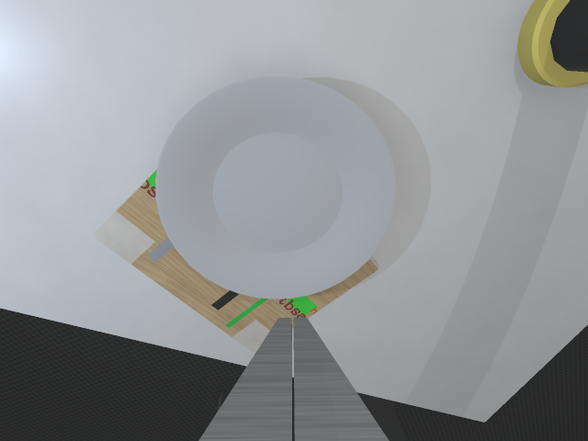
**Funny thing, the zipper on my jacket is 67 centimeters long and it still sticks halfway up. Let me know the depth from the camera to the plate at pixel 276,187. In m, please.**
0.329

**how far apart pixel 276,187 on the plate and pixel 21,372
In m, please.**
2.149

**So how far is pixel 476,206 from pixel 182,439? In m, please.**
2.361

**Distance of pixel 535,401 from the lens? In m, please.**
2.011

